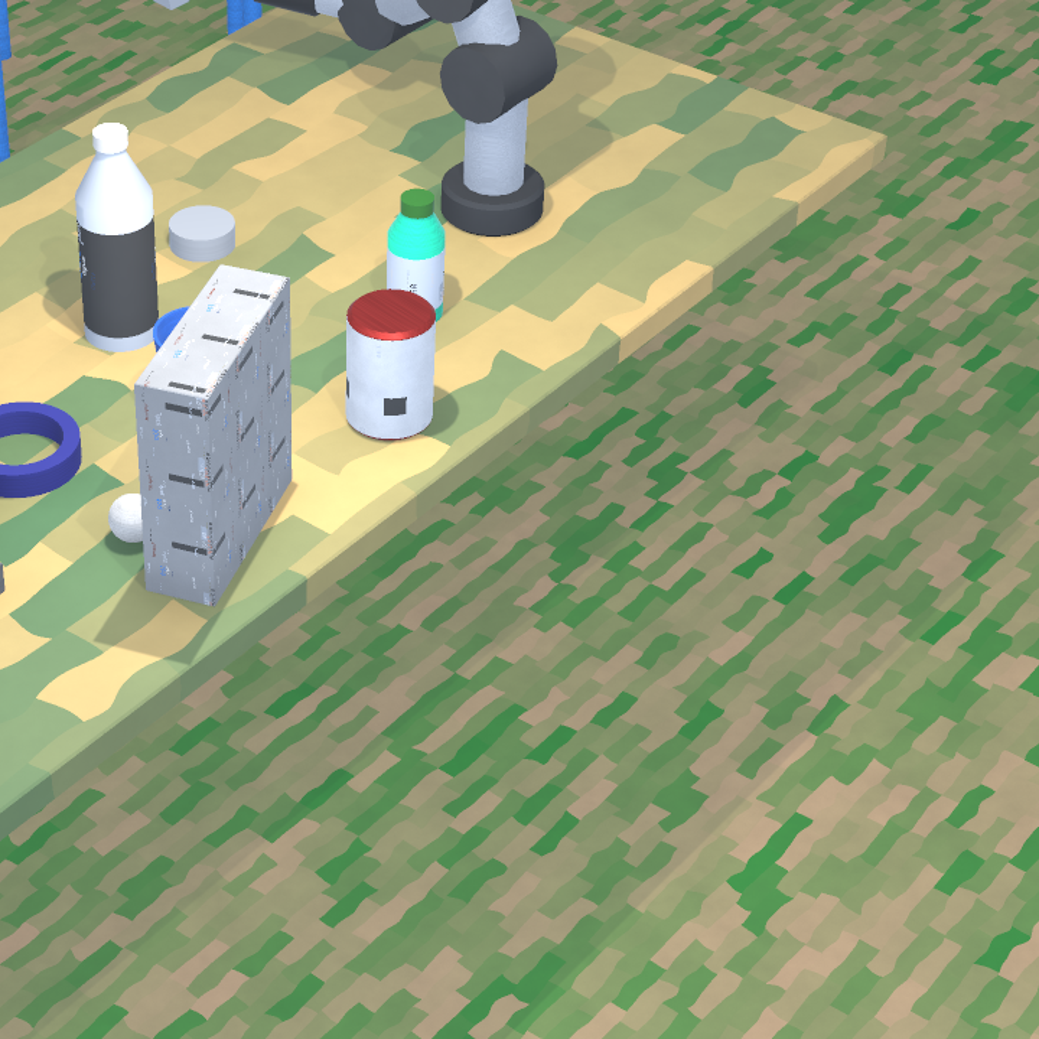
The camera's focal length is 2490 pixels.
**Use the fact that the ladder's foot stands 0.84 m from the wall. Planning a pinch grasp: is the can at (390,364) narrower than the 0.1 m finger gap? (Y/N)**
Y

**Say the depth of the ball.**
1.99 m

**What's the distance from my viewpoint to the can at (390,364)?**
2.06 m

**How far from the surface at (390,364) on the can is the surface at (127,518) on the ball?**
0.26 m

